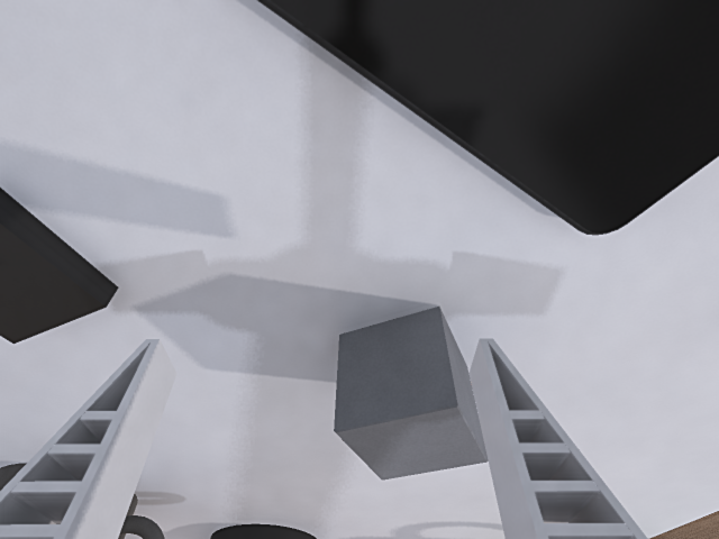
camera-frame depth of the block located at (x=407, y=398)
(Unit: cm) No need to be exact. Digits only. 14
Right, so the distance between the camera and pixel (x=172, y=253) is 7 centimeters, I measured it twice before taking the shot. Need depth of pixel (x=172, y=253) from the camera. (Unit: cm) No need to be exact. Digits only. 7
